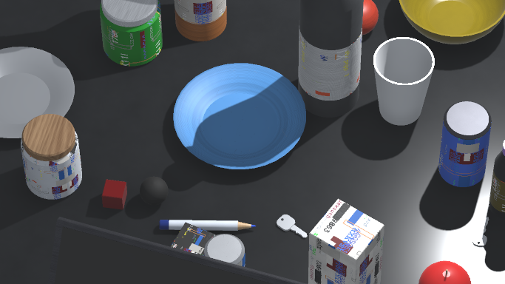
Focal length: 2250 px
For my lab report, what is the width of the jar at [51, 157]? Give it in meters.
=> 0.08
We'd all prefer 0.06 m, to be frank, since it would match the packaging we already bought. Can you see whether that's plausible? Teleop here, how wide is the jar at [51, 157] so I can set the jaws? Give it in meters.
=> 0.08
